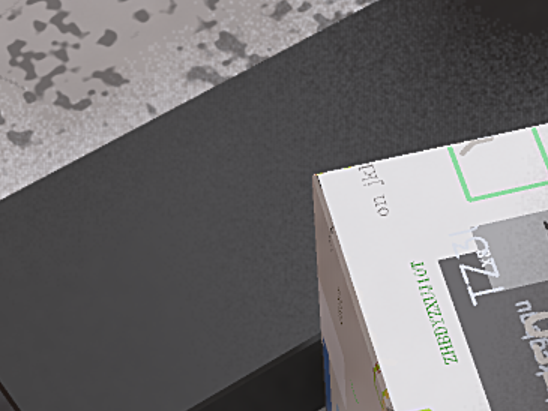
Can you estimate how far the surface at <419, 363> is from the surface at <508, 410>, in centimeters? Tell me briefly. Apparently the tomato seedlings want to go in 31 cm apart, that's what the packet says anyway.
Measured in 3D, the distance from the surface at <508, 410> to the surface at <419, 363> is 1.5 cm.
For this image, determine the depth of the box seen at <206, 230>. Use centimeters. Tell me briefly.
Along the camera's viewing axis, the box seen at <206, 230> is 40.4 cm out.
